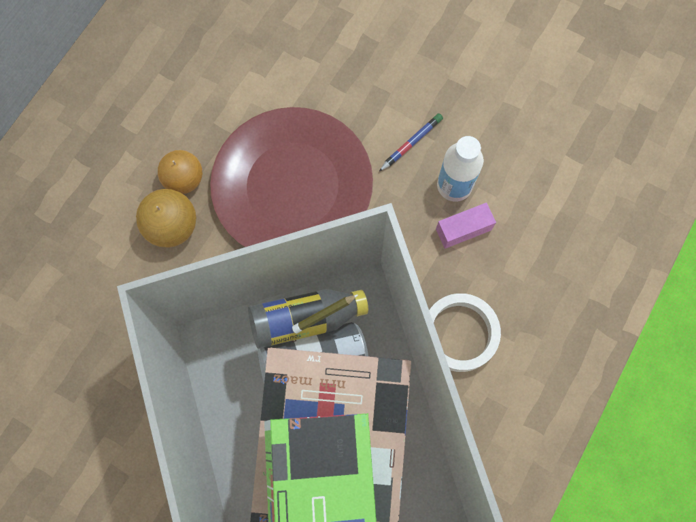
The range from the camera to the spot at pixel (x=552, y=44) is 105.7 cm.
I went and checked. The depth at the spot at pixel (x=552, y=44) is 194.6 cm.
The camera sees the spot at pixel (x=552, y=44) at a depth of 194.6 cm.
